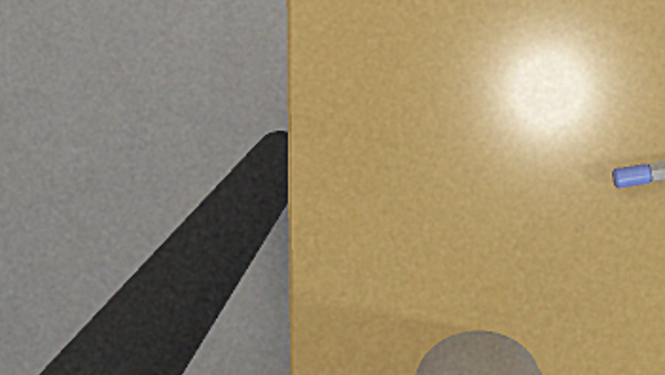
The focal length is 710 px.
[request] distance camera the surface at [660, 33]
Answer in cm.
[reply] 26.4 cm.
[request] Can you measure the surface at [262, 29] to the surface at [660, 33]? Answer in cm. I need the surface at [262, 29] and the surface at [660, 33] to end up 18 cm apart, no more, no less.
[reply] 89.6 cm.
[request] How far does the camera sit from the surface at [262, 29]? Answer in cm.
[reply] 111.3 cm.
